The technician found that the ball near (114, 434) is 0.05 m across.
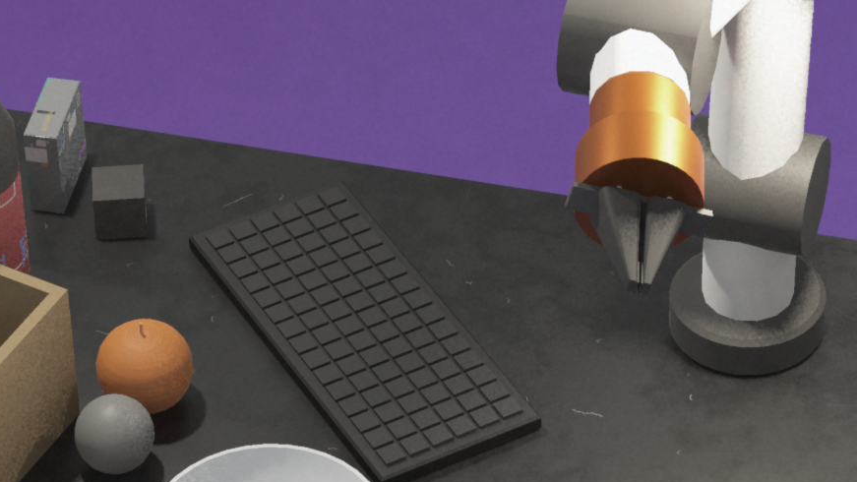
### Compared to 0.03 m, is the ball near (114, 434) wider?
Yes.

